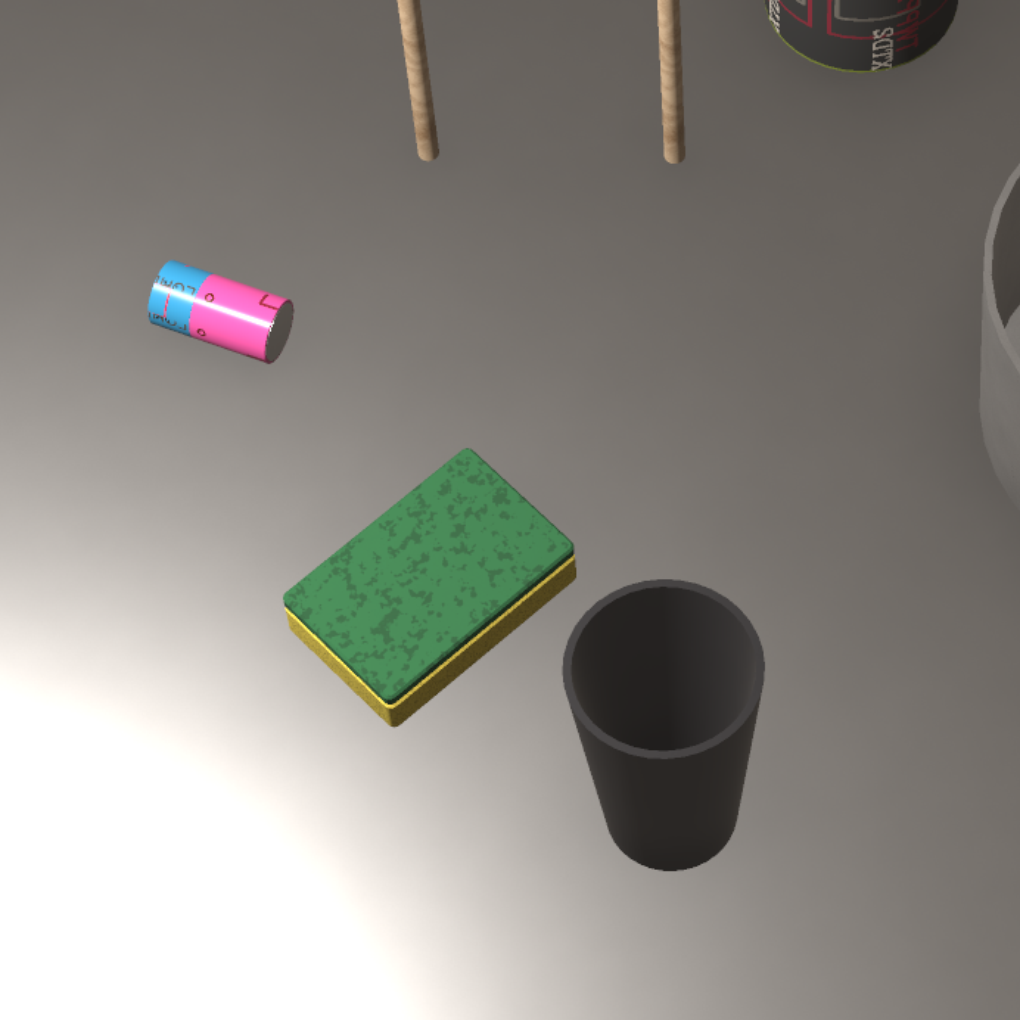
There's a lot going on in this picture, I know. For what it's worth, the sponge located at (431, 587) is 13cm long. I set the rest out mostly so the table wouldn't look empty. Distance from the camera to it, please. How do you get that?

True span = 13.0 cm, as given
Opposite edges: (330, 668), (530, 503)
Span in the image = sqrt((530 - 330)^2 + (668 - 503)^2) = 259 px
Focal length: about 4170 px
Depth = focal length * true span / span in the image = 4170 * 13.0 / 259 = 209.3 cm
